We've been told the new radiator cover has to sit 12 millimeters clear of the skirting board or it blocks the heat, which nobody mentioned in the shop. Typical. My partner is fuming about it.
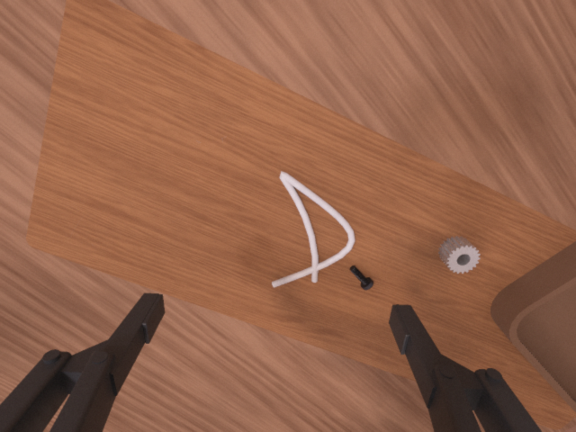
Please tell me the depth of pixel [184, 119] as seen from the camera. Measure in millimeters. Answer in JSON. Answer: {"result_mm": 241}
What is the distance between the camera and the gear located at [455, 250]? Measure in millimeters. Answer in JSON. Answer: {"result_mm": 267}
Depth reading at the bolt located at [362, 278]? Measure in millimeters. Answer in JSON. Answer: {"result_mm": 287}
